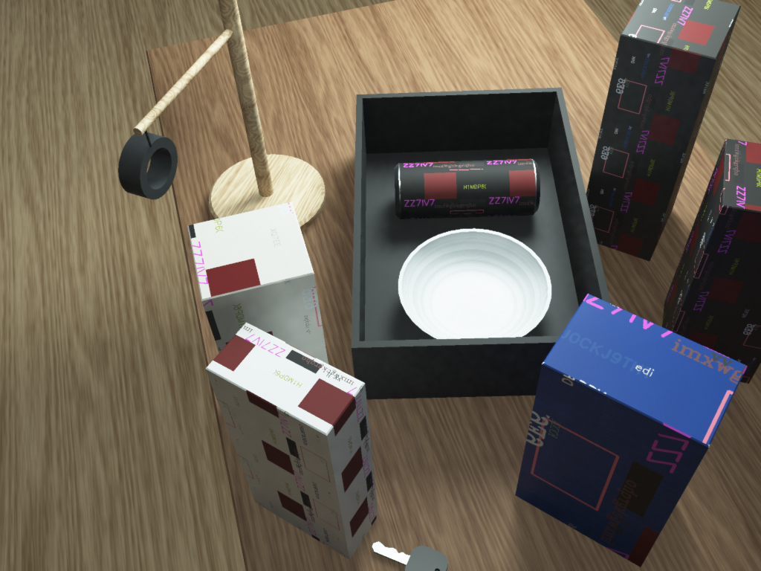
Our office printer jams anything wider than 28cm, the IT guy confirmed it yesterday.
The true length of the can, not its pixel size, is 13.3cm.
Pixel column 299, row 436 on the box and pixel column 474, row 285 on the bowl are 30.7cm apart.
